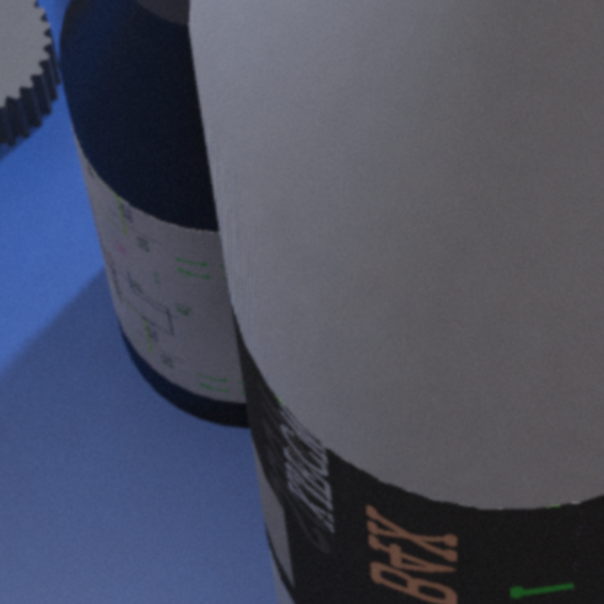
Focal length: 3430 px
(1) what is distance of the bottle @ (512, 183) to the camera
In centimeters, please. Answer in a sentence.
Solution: Relative to the camera, the bottle @ (512, 183) sits at a depth of 42.6 cm.
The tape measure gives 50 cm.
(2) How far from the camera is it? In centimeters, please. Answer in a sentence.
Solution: Relative to the camera, the bottle @ (512, 183) sits at a depth of 50 cm.
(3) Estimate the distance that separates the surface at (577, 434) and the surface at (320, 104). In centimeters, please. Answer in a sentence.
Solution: The Euclidean distance from the surface at (577, 434) to the surface at (320, 104) measures 9 cm.
